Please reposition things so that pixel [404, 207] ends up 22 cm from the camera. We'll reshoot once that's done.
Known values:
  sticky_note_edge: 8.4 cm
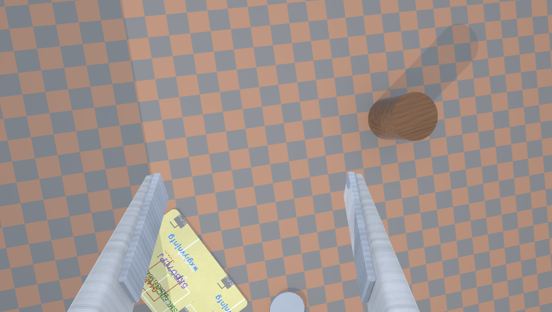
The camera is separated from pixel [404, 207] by 27 cm.
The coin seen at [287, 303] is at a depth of 26 cm.
